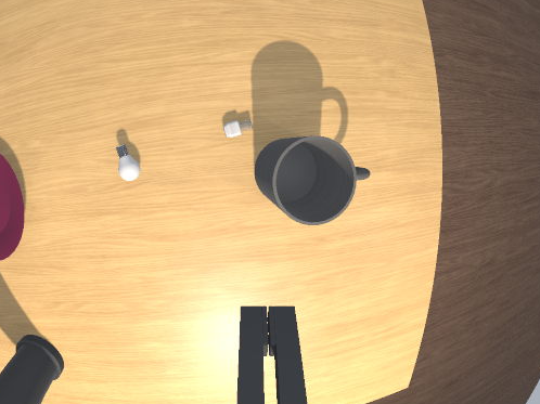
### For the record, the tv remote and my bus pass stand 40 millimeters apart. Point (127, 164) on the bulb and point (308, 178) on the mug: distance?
220 millimeters

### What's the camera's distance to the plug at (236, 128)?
333 millimeters

